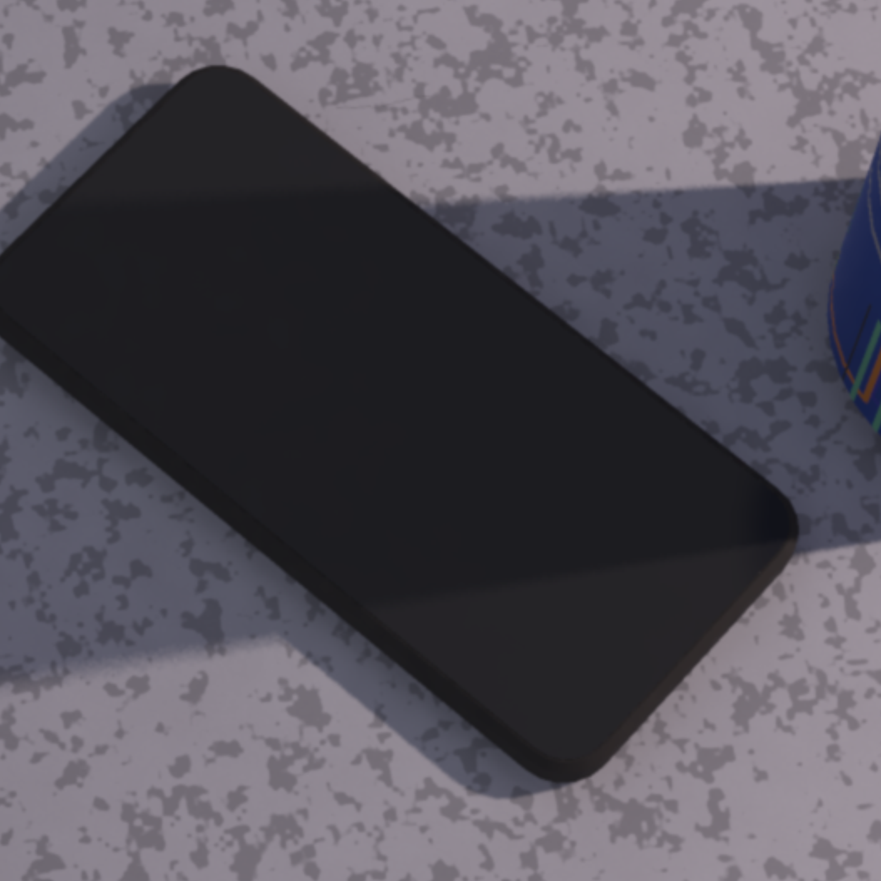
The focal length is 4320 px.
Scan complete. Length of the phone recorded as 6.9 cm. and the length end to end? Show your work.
True size = 6.9 cm (from the question)
No estimate is needed, so the answer is 6.9 cm.
